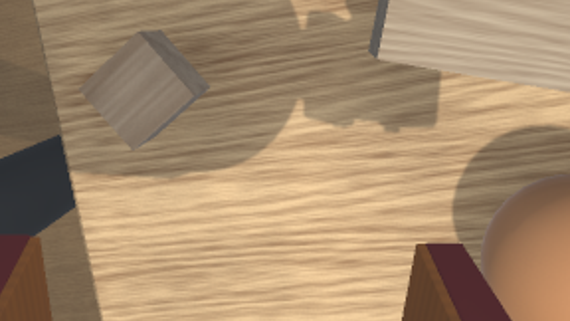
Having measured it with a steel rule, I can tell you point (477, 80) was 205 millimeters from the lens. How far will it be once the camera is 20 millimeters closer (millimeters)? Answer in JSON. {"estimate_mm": 185}
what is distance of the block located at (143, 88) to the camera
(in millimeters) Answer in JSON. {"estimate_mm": 189}
